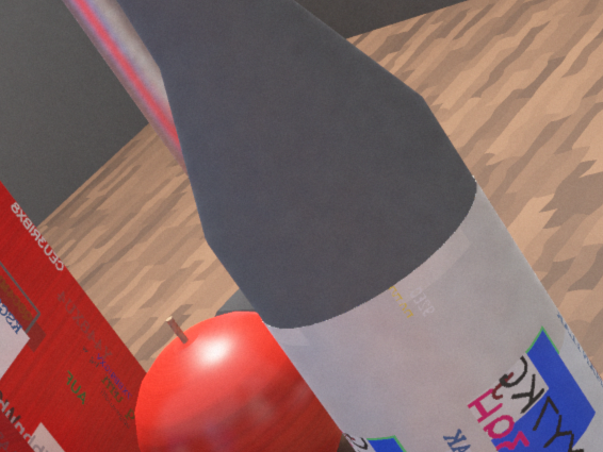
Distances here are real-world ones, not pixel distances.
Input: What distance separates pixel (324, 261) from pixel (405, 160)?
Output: Roughly 1.1 in
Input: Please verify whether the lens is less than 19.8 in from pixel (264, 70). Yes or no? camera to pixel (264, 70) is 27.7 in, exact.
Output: No
